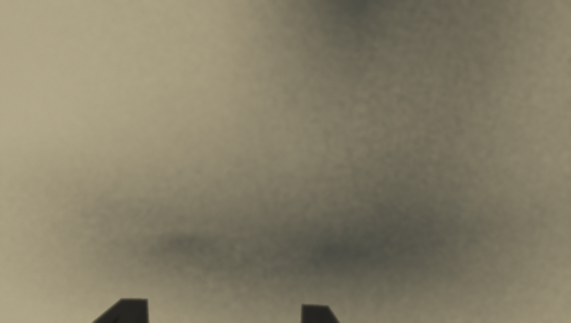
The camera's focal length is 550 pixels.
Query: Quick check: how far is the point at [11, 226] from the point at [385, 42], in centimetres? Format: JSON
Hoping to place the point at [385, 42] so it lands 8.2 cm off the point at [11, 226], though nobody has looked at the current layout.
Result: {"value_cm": 9.9}
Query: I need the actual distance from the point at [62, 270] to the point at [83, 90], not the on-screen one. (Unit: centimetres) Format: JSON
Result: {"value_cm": 5.1}
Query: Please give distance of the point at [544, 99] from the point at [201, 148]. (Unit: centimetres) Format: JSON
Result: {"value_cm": 7.2}
